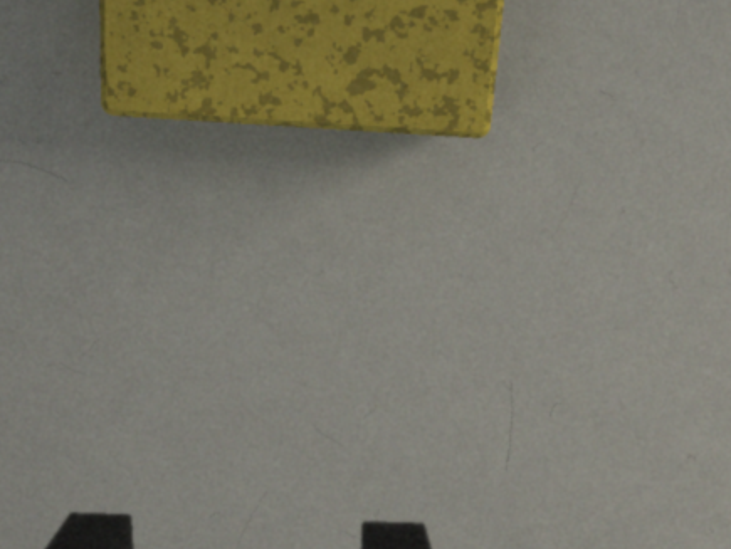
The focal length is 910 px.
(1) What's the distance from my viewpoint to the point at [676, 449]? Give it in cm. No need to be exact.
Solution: 32 cm.
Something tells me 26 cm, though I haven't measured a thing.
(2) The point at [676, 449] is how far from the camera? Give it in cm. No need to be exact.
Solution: 32 cm.
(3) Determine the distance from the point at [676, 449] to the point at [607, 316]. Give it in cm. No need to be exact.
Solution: 6 cm.
